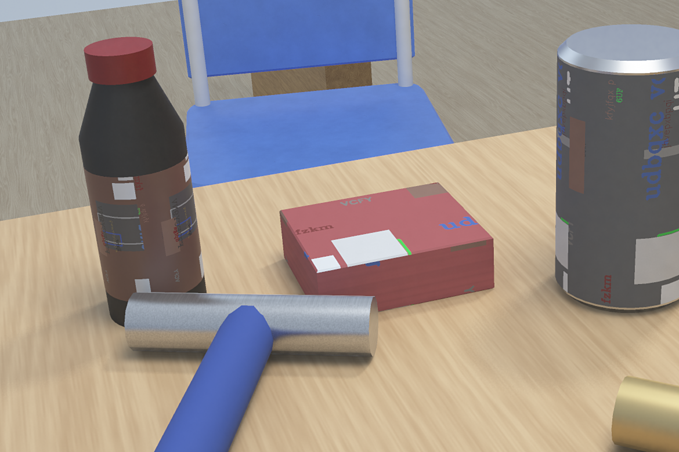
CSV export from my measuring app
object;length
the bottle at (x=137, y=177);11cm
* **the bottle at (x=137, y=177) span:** 11cm
